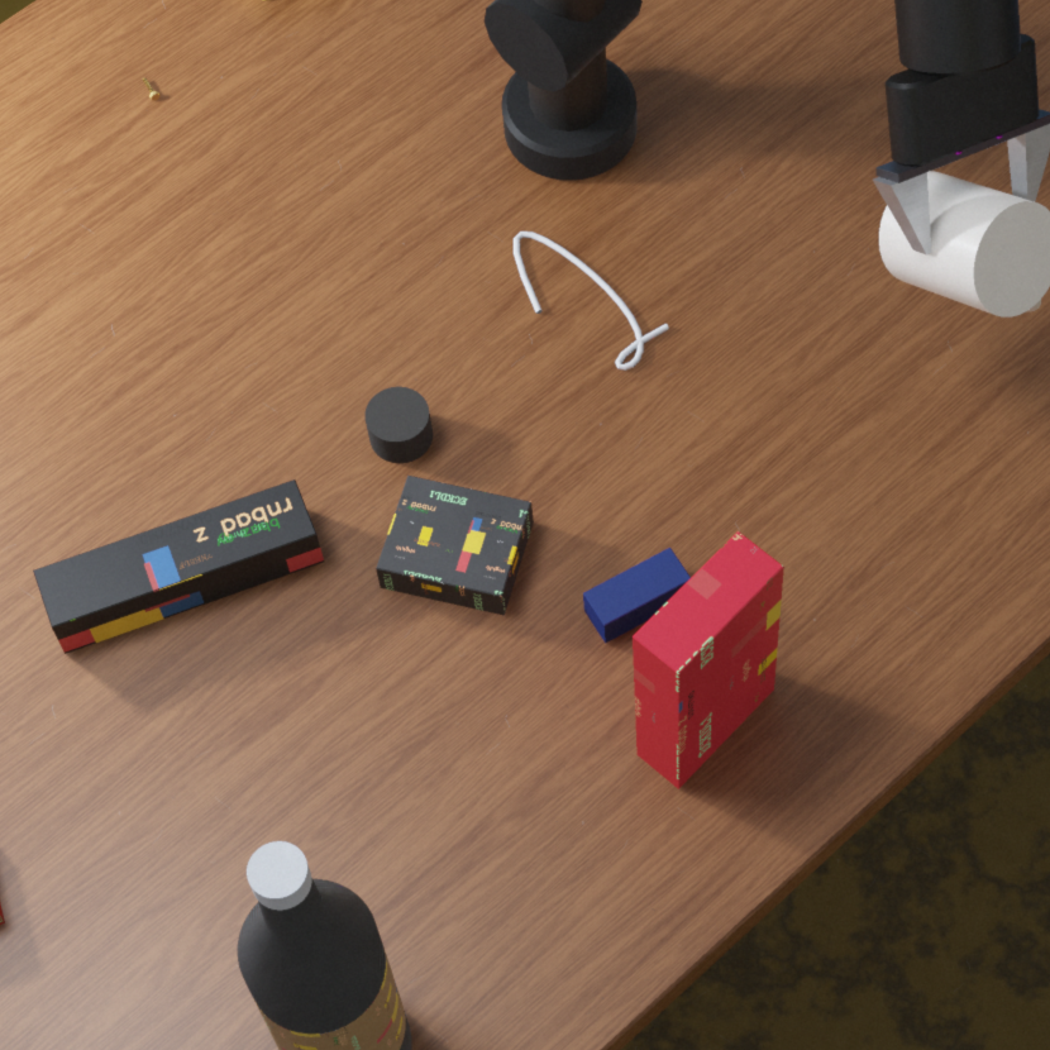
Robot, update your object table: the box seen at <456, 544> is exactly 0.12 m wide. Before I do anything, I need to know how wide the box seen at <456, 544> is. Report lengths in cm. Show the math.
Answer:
Actual size ≈ 12.0 cm (as stated)
Answer: 12.0 cm
